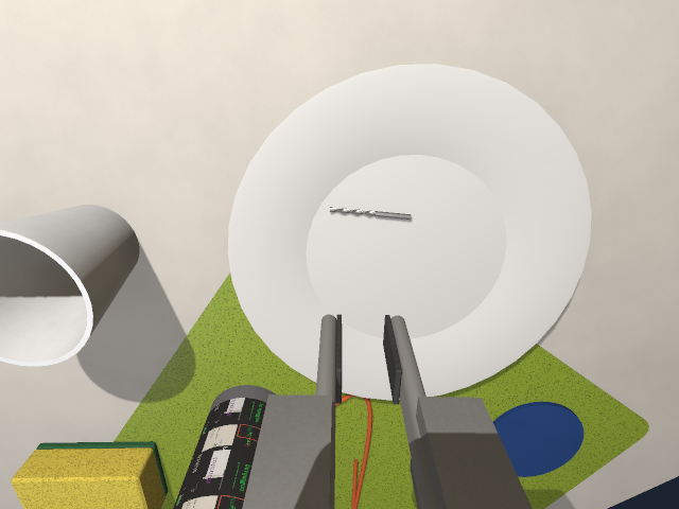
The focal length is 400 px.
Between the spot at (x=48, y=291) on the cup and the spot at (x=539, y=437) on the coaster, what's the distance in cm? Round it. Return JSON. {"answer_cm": 42}
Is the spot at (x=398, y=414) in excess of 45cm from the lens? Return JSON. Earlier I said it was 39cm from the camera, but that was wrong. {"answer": false}
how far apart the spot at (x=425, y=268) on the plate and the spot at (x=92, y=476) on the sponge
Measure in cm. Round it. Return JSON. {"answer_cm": 32}
